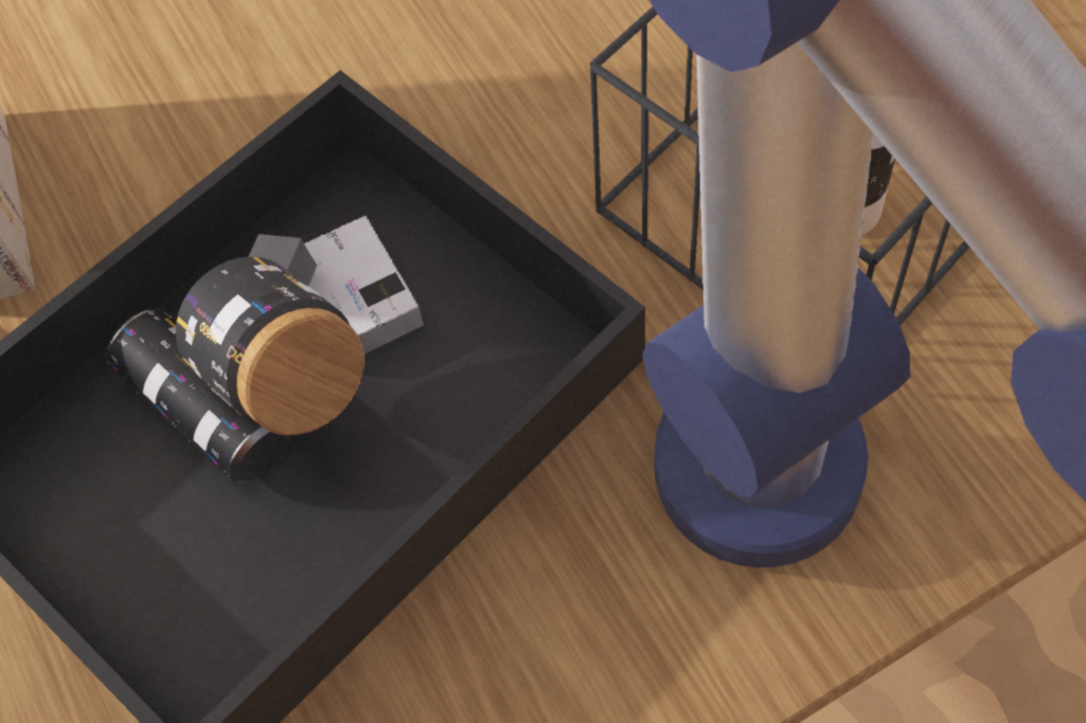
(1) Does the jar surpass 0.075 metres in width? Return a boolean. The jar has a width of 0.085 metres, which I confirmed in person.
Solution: True
